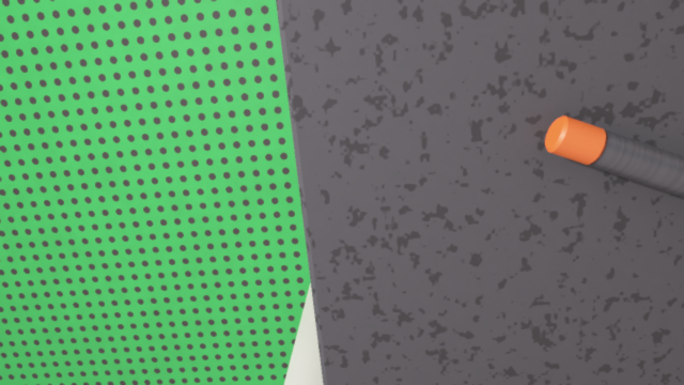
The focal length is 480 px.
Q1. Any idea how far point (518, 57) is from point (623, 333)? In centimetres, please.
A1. 10.6

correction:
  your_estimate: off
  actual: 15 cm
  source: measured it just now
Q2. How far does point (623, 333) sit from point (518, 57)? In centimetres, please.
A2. 15

